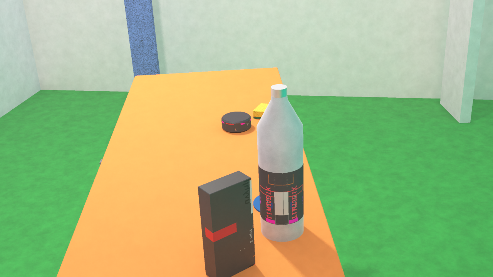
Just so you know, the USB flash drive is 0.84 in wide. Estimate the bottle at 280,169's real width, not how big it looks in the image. 3.4 in.
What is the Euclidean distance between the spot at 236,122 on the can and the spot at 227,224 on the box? 25.6 in.
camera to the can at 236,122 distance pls 64.6 in.
